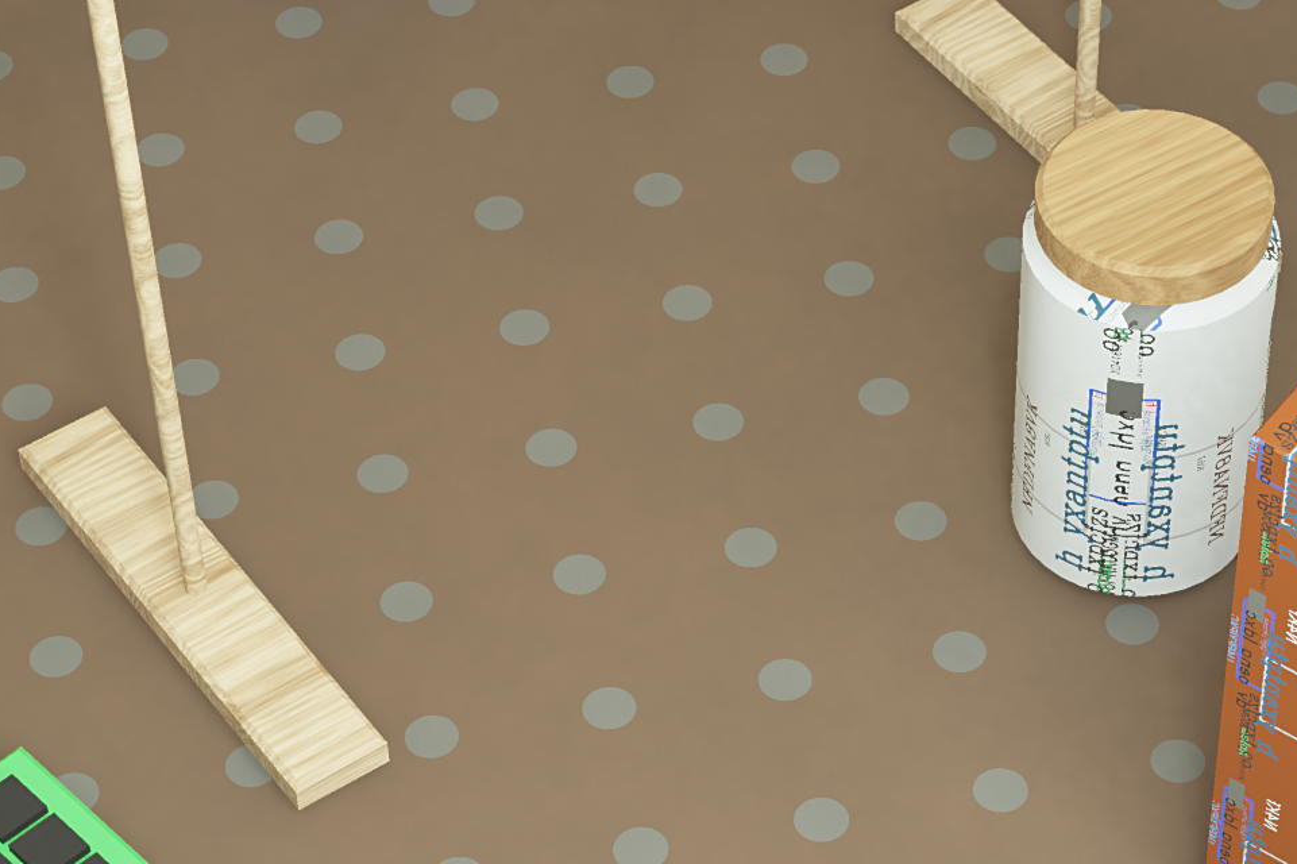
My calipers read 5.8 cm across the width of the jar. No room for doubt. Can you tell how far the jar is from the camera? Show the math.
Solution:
Physical span ≈ 5.8 cm, as given
Edges: (1018, 344), (1267, 361)
Apparent span = √((1267 - 1018)² + (361 - 344)²) = 250 px
Focal length ≈ 4390 px
Depth = focal length × physical span / apparent span = 4390 × 5.8 / 250 = 101.8 cm
